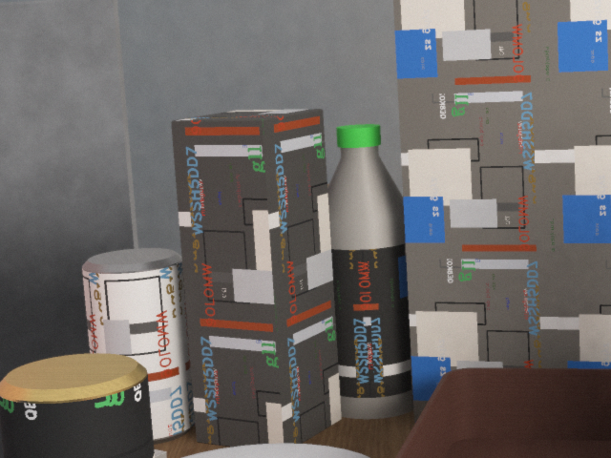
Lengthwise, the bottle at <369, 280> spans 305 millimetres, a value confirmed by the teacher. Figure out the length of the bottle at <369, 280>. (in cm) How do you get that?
Real span ≈ 30.5 cm (your figure)
No estimate is needed, so the answer is 30.5 cm.
